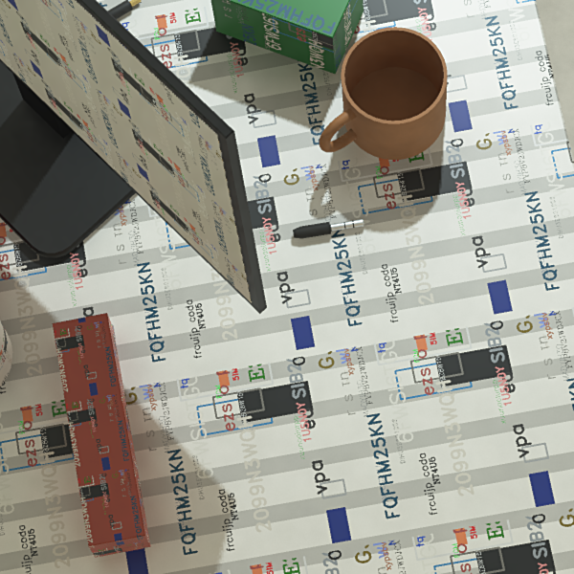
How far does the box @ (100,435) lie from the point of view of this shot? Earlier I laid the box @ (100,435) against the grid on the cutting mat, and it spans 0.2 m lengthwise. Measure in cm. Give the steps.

Physical span: about 20.0 cm (your figure)
Opposite edges: (81, 318), (120, 552)
Span in the image = sqrt((120 - 81)^2 + (552 - 318)^2) = 237 px
Focal length: about 2300 px
Distance = focal length * physical span / span in the image = 2300 * 20.0 / 237 = 194.1 cm
